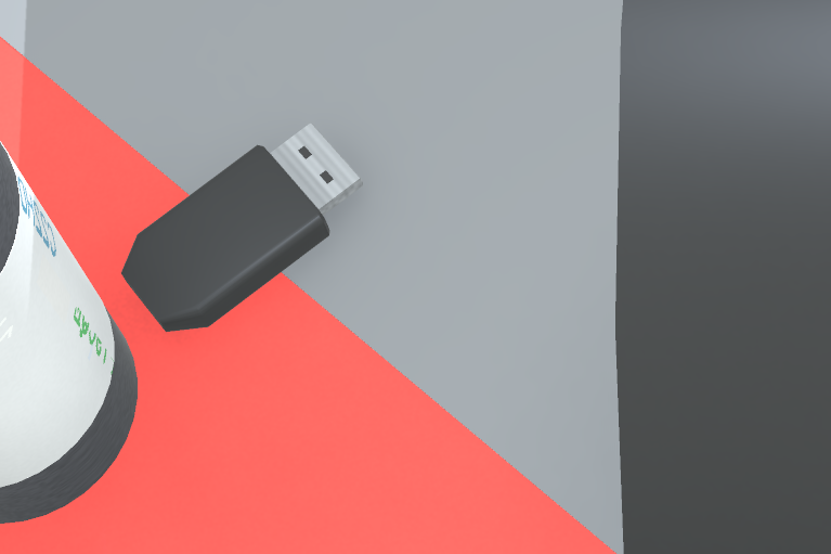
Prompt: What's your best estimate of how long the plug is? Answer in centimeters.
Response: 4.1 cm.

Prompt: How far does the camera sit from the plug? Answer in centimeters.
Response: 42 cm.

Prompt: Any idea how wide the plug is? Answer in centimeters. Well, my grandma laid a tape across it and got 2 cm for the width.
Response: 2 cm.

